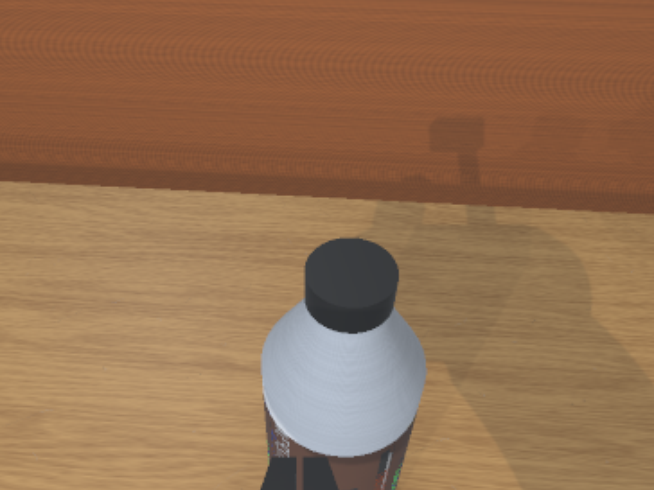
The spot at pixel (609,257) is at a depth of 43.5 centimetres.
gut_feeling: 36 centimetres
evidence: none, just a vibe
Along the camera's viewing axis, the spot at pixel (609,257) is 43.5 centimetres out.
